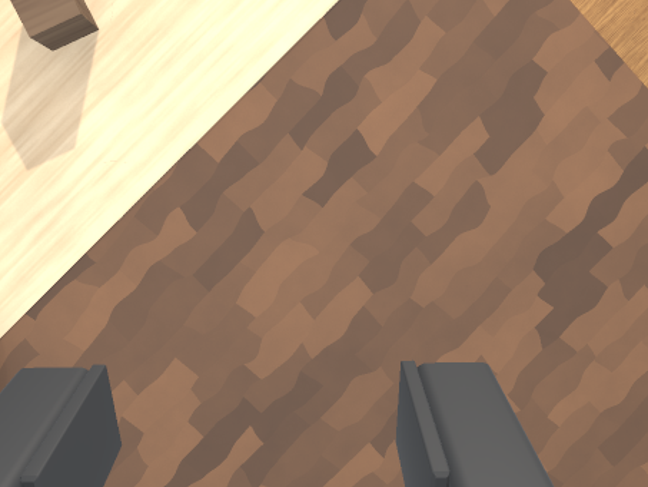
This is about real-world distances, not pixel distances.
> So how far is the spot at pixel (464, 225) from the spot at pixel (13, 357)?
327 millimetres
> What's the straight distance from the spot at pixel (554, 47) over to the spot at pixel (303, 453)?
339 millimetres
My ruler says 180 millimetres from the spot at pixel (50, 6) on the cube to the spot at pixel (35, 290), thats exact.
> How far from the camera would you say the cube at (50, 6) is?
292 millimetres
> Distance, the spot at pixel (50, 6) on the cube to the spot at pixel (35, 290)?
180 millimetres
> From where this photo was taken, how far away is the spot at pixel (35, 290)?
342 millimetres
